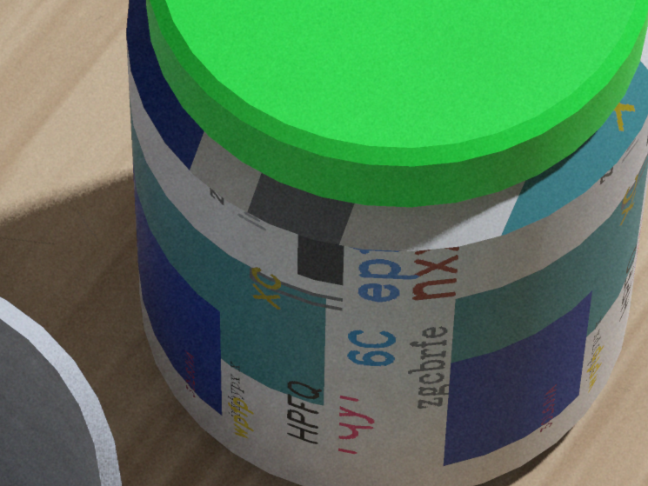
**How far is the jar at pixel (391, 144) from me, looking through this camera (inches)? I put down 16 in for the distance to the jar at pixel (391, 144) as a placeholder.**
In camera coordinates, the jar at pixel (391, 144) has a depth of 23 in.

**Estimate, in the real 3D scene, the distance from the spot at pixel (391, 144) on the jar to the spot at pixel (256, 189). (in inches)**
The vector from the spot at pixel (391, 144) on the jar to the spot at pixel (256, 189) has a length of 1 in.

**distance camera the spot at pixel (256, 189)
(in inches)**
The spot at pixel (256, 189) is at a depth of 24 in.

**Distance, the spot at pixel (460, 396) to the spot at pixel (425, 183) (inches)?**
The straight-line distance between the spot at pixel (460, 396) and the spot at pixel (425, 183) is 2 in.

